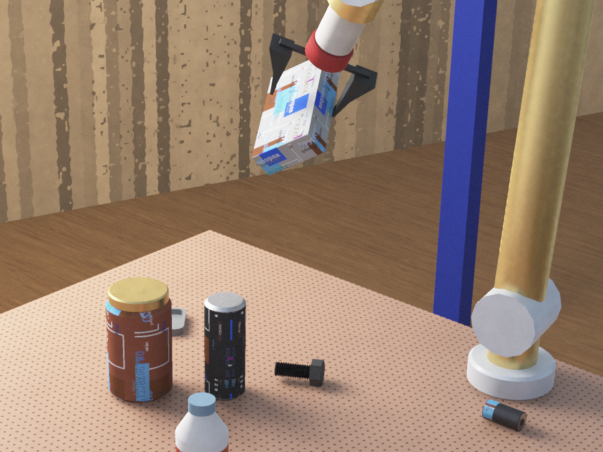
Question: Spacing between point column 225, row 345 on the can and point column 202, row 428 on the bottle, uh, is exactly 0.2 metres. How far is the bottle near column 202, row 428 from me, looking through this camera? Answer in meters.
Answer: Around 1.18 metres

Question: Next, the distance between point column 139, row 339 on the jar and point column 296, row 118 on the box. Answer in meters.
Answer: Around 0.3 metres

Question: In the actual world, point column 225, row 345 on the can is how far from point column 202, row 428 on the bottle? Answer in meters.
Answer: 0.2 metres

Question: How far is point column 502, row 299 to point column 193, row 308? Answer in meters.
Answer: Around 0.41 metres

